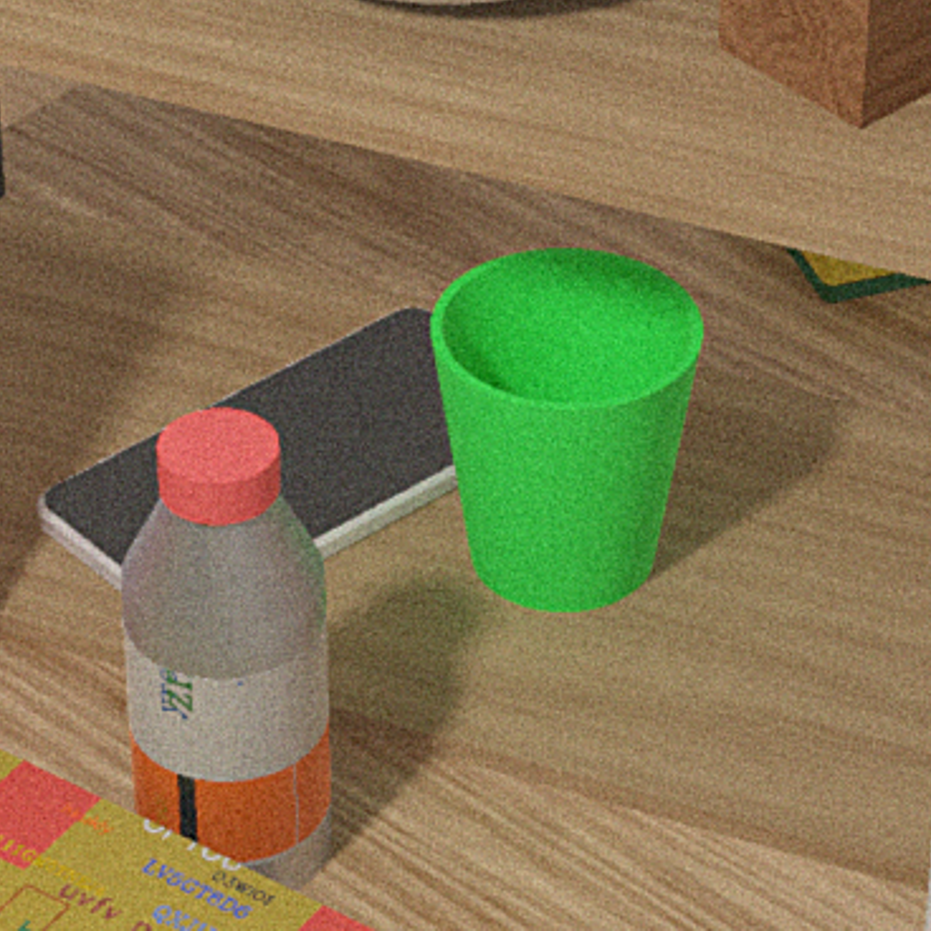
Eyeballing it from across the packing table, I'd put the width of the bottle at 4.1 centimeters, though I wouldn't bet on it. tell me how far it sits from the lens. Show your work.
Real size ≈ 5.0 cm
Edges: (126, 653), (326, 648)
Apparent size = √((326 − 126)² + (653 − 648)²) = 200 px
Focal length ≈ 4370 px
Distance = focal length × real size ÷ apparent size = 4370 × 5.0 ÷ 200 = 109.2 cm
